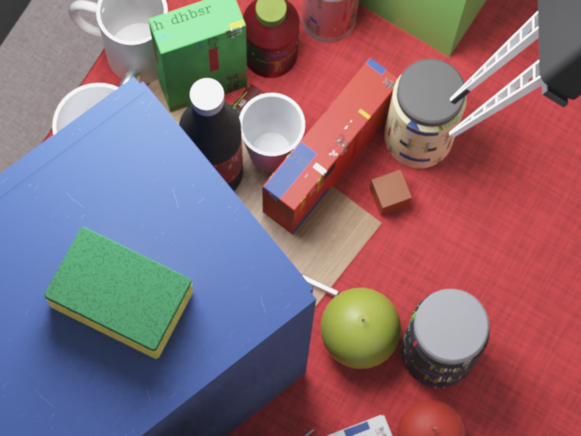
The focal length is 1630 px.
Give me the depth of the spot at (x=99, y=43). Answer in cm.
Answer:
237 cm
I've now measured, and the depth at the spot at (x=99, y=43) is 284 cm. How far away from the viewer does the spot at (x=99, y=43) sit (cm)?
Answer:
284 cm
